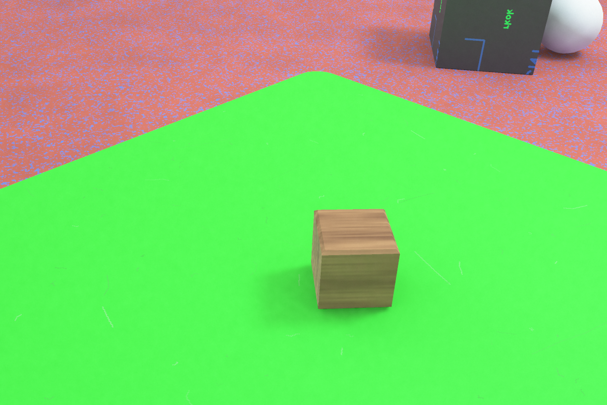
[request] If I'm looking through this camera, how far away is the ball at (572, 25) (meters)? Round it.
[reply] 0.53
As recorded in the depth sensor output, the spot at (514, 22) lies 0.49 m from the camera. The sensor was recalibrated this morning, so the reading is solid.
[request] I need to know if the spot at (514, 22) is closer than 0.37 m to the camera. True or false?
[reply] False.
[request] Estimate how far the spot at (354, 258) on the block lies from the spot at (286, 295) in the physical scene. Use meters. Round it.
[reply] 0.04
